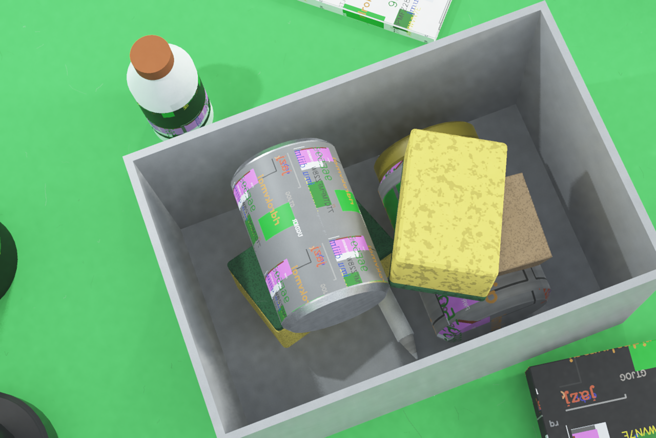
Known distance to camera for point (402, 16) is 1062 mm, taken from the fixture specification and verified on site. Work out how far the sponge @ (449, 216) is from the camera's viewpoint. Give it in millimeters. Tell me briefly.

Depth: 813 mm.

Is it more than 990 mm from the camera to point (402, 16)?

yes

